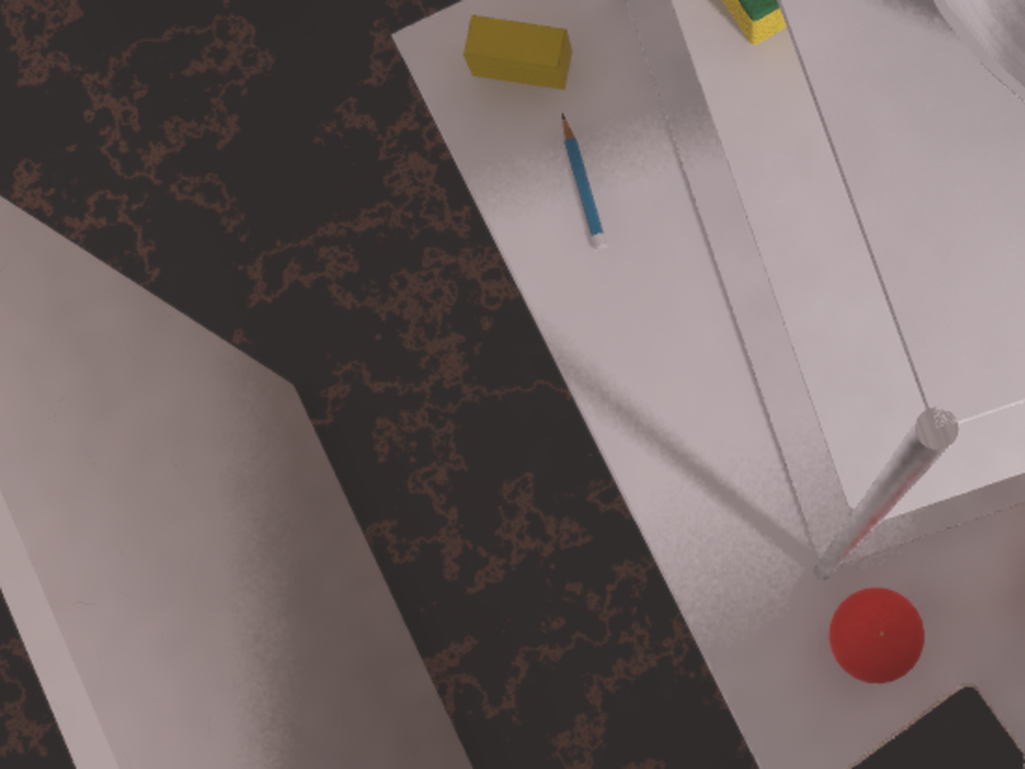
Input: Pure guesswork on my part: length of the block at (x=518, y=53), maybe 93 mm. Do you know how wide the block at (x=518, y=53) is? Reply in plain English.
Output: My estimate is 41 mm.
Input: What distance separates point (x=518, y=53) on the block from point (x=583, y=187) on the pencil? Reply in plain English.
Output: Straight line: 104 mm.
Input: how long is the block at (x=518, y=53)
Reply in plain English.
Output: My estimate is 75 mm.
